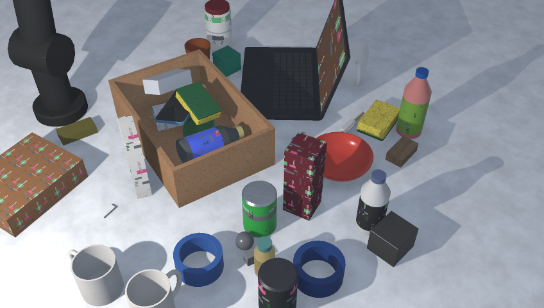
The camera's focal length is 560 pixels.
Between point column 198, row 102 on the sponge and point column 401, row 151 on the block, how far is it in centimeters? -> Just about 51.1 cm.
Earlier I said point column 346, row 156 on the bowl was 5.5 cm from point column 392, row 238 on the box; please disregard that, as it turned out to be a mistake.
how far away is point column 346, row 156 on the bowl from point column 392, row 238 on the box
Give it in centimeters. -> The distance is about 30.6 cm.
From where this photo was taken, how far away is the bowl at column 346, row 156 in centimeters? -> 139.2 cm.
